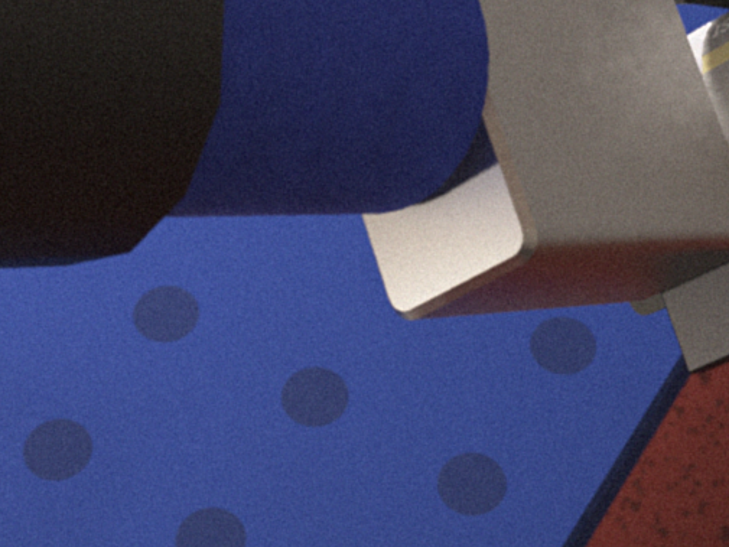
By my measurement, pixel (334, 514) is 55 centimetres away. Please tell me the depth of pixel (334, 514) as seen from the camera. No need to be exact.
55 centimetres
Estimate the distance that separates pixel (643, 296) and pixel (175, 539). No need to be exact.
25 centimetres
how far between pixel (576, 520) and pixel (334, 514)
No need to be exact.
7 centimetres
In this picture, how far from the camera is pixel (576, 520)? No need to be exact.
55 centimetres
